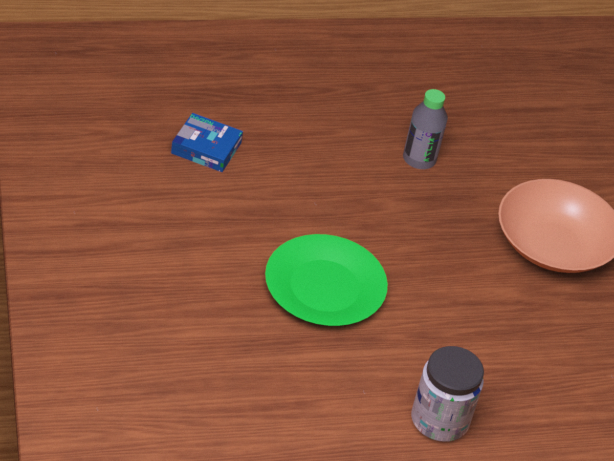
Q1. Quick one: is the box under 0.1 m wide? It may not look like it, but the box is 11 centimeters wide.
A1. Nope

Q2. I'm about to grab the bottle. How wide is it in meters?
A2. 0.06 m

